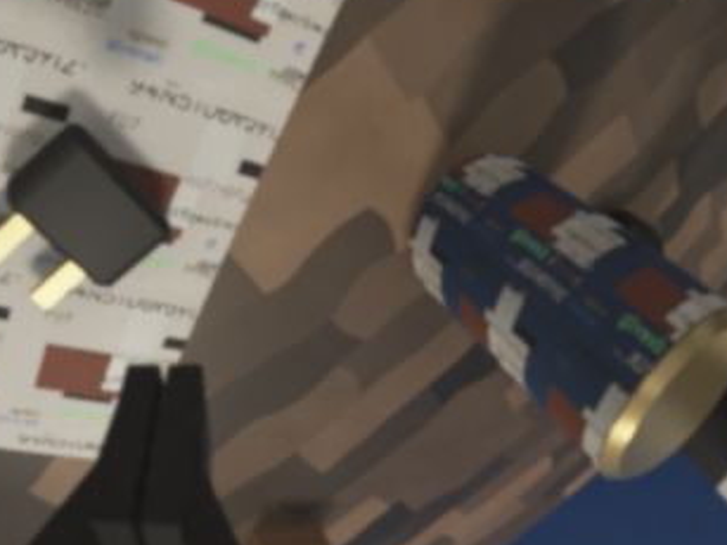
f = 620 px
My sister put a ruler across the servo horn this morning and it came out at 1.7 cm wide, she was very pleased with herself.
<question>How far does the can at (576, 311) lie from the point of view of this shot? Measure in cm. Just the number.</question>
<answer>17.5</answer>
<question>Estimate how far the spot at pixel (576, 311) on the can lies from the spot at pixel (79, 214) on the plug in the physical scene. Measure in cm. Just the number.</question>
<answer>14.3</answer>
